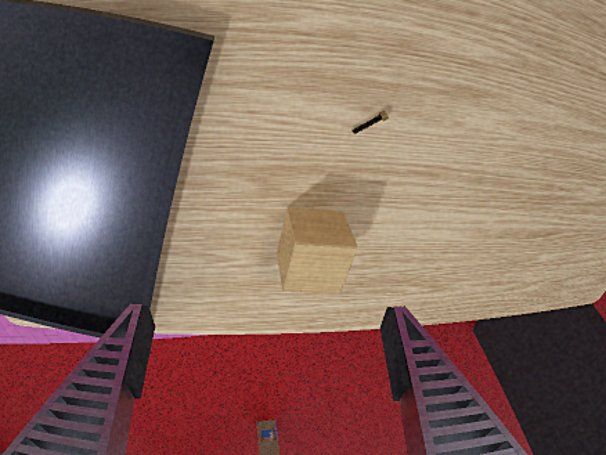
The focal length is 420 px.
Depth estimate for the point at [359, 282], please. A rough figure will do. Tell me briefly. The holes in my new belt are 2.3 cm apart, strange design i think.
Estimated at 34 cm.
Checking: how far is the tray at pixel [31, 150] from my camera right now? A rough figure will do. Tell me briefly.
Depth: 22 cm.
